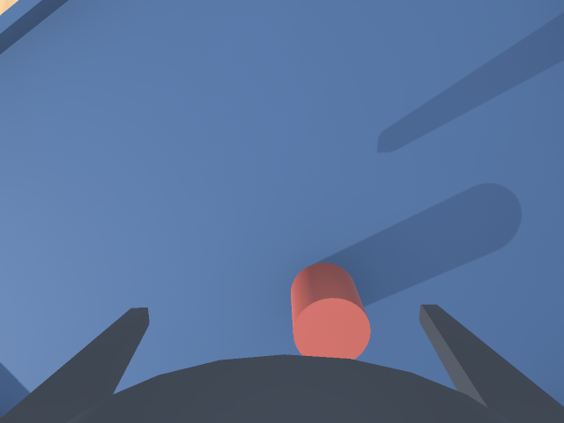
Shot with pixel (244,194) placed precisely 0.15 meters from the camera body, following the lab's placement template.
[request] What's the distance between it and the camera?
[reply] 0.15 meters.
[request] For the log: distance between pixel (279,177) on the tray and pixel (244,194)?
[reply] 0.013 meters.
